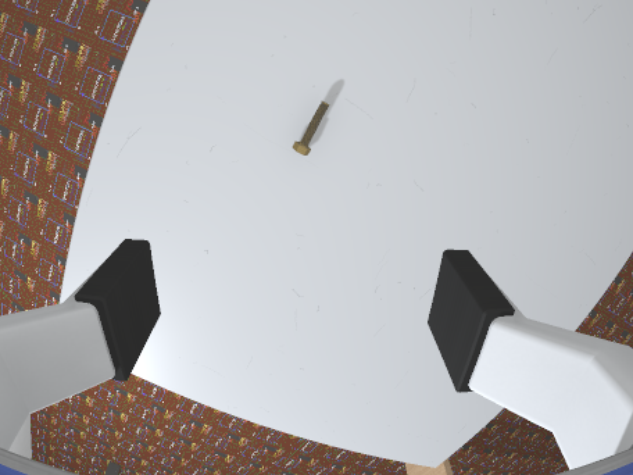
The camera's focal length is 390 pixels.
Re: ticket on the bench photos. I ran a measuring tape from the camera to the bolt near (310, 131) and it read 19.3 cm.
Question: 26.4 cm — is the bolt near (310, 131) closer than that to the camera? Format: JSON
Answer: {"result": true}

